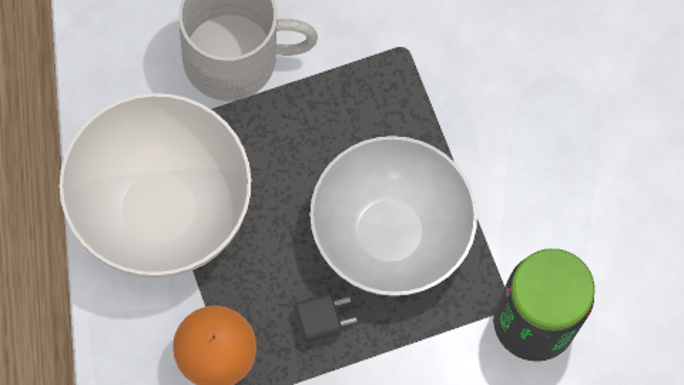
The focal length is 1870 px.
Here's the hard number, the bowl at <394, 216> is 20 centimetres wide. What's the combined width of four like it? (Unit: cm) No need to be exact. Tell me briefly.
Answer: That would be 80 centimetres.
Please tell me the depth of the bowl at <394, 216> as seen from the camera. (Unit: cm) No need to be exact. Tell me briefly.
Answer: The depth is 235 centimetres.
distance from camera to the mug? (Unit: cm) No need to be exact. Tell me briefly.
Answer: 241 centimetres from the camera.
